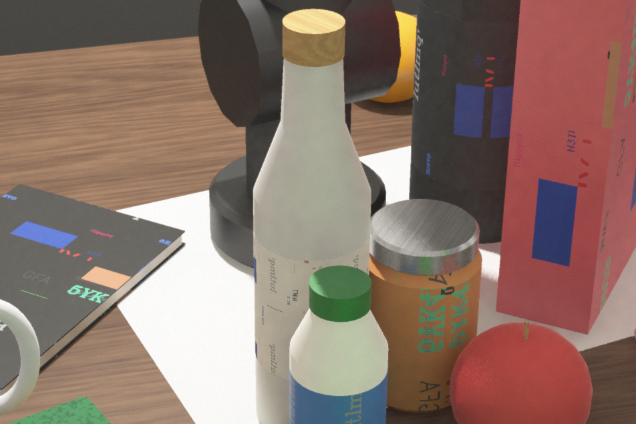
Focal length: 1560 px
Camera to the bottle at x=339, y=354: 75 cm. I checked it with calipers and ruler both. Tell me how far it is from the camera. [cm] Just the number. 75
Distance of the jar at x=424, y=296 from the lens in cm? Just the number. 82
